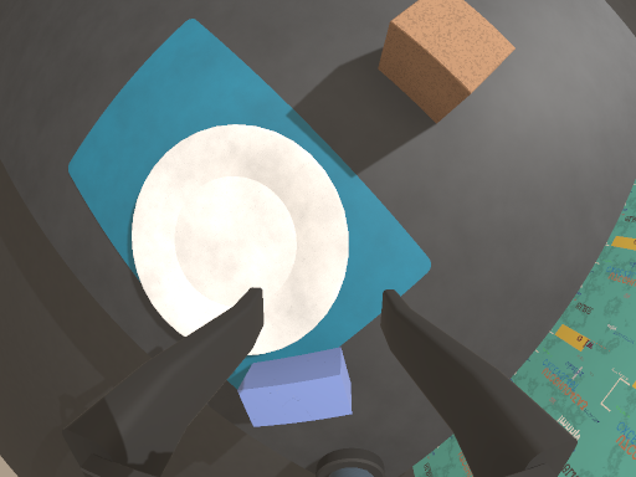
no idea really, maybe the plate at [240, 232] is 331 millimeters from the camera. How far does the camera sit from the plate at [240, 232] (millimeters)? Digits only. 296
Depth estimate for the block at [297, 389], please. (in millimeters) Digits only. 253
